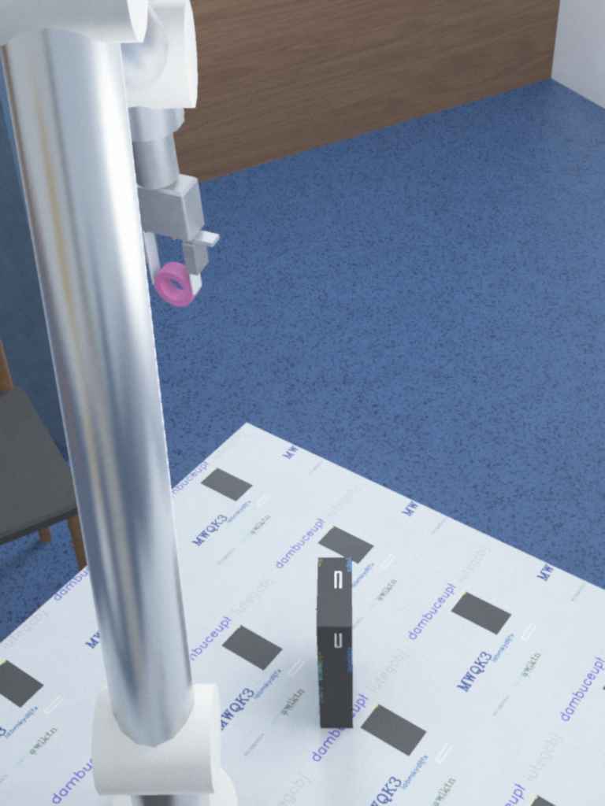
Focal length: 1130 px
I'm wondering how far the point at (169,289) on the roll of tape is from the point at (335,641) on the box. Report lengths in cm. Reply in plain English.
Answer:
Somewhere around 43.9 cm.
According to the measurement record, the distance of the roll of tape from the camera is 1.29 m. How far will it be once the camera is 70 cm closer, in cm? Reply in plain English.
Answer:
That would be 59 cm.
